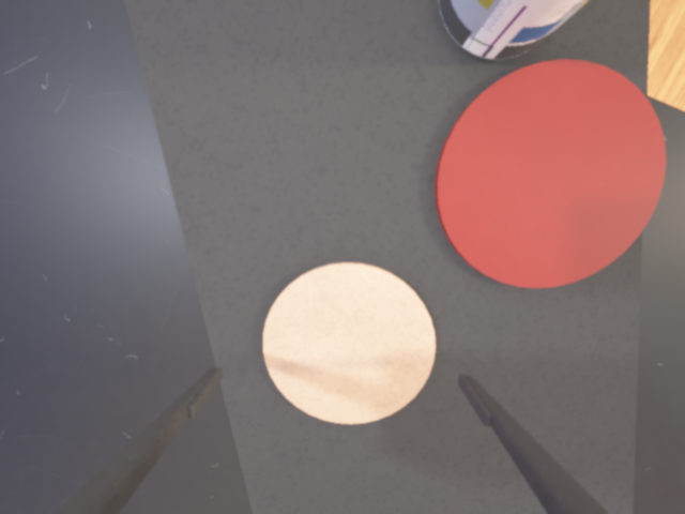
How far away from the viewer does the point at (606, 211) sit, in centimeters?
12.9cm from the camera.
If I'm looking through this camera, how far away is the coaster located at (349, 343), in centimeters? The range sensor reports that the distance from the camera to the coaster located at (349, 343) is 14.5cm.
From what you told me, 14.5cm.
